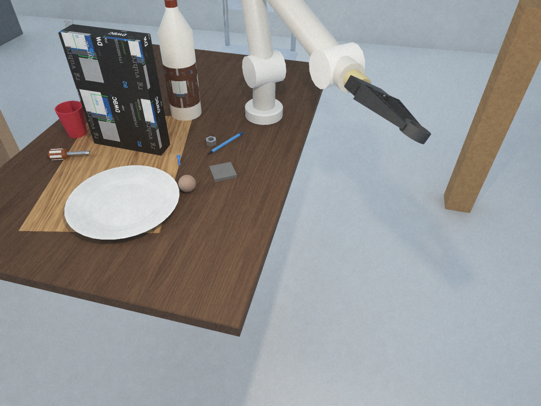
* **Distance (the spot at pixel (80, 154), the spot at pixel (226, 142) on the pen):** 36.3cm
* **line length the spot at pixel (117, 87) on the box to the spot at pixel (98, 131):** 16.5cm
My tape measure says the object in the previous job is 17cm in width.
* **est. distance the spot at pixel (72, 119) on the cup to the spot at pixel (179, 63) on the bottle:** 31cm
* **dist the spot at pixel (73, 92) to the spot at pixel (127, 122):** 222.1cm
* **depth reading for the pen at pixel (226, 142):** 109.4cm
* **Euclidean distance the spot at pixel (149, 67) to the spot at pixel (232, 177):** 30.9cm
